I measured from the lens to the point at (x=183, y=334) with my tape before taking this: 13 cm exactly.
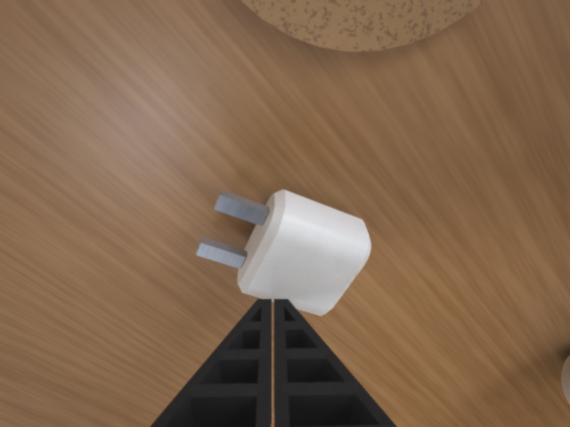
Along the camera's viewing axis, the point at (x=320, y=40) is 8 cm out.
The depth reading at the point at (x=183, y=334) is 13 cm.
